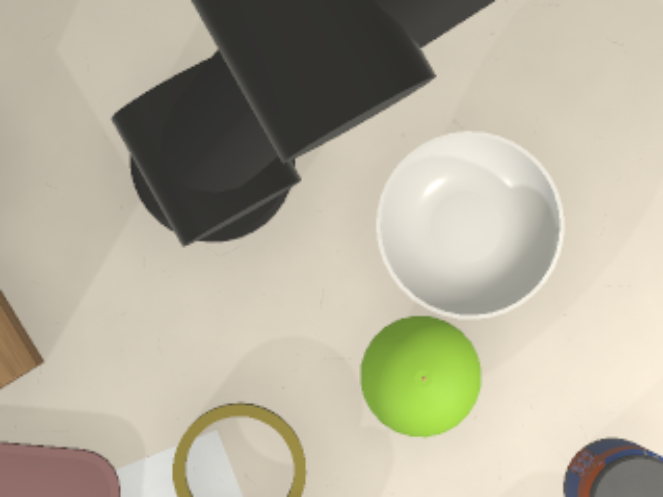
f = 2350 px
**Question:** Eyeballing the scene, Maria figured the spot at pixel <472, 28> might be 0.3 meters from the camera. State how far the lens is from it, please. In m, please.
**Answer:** ~1.66 meters.

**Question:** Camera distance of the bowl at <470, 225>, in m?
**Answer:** ~1.66 meters.

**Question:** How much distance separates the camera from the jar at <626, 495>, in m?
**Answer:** ~1.52 meters.

